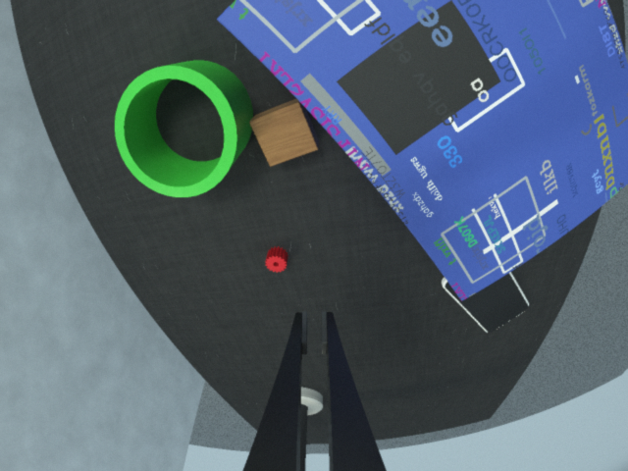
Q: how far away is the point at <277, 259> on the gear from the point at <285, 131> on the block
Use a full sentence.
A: A string stretched from the point at <285, 131> on the block to the point at <277, 259> on the gear would measure 12.1 cm.
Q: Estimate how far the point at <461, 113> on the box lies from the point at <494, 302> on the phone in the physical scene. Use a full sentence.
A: As the crow flies, the point at <494, 302> on the phone to the point at <461, 113> on the box is 27.8 cm.
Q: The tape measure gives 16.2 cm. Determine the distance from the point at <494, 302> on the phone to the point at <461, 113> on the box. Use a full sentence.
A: A straight line from the point at <494, 302> on the phone to the point at <461, 113> on the box would be 16.2 cm long.
